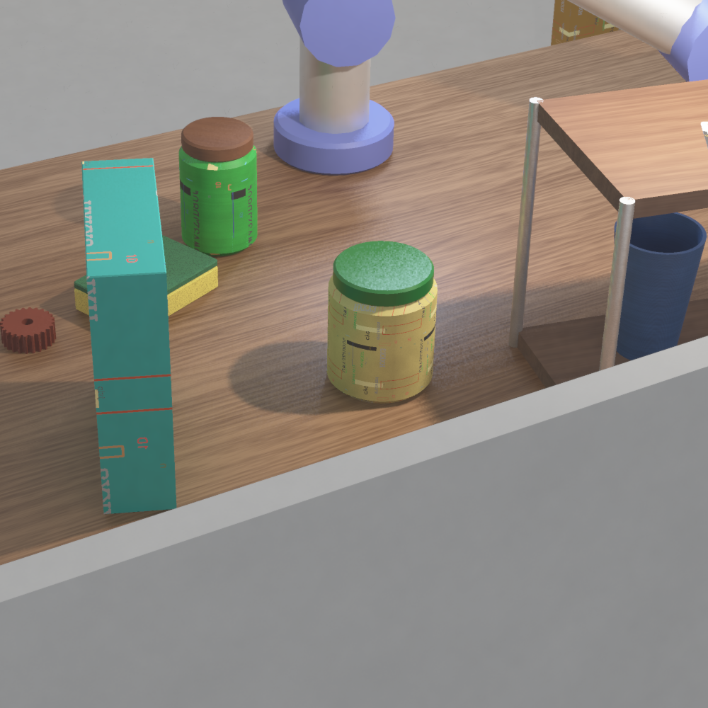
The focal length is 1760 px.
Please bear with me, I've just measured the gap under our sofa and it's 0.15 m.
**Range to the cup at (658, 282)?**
1.39 m.

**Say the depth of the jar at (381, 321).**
1.364 m.

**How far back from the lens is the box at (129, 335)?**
1.207 m.

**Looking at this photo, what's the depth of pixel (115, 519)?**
1.286 m.

